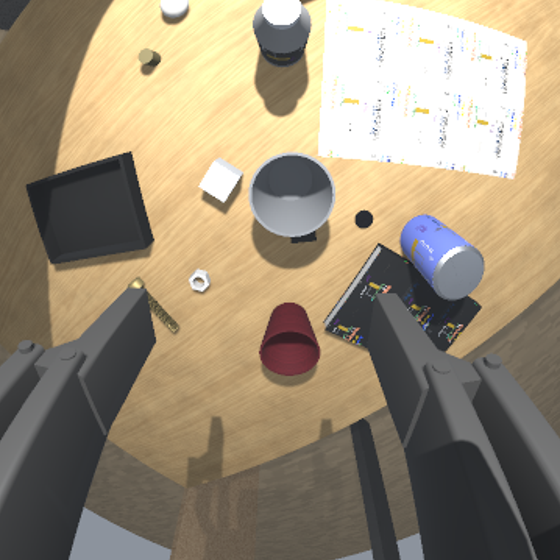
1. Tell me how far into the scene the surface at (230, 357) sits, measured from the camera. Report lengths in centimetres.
53 centimetres
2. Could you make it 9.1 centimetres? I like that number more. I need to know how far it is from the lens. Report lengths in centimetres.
53 centimetres
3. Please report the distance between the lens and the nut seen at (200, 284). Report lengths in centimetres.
46.3 centimetres
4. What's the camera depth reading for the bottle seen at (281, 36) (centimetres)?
22.3 centimetres
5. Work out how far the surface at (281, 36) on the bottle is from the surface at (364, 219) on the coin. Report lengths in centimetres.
25.5 centimetres
